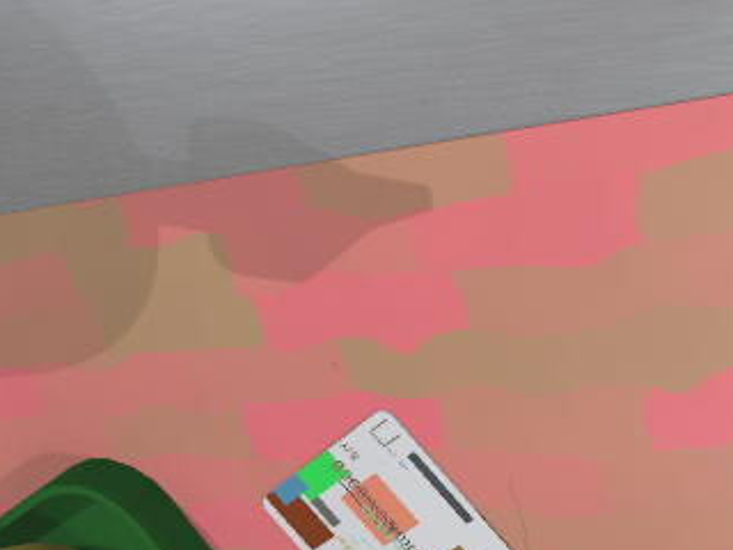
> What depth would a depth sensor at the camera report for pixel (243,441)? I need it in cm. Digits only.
24.8
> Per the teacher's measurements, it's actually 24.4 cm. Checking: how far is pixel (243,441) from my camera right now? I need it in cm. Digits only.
24.4
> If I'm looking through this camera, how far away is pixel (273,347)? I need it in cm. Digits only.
22.9
